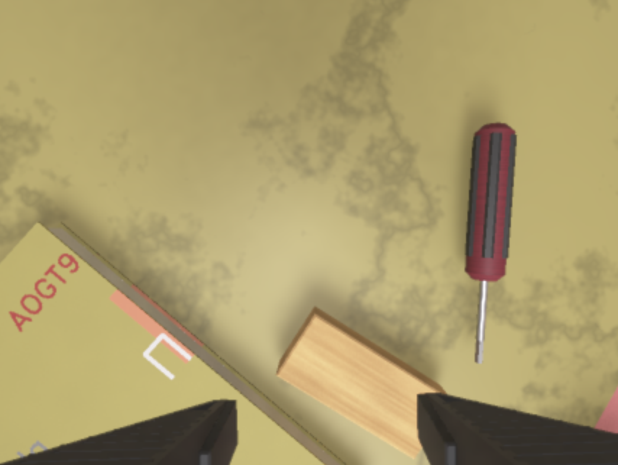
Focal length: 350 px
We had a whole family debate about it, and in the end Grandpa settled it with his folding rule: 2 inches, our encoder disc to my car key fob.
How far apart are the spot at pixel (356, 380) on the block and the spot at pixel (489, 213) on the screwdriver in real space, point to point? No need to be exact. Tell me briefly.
My estimate is 3 inches.
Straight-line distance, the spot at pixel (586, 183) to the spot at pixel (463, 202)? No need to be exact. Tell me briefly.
2 inches or so.
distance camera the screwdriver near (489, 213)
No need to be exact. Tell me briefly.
Its depth is about 5 inches.
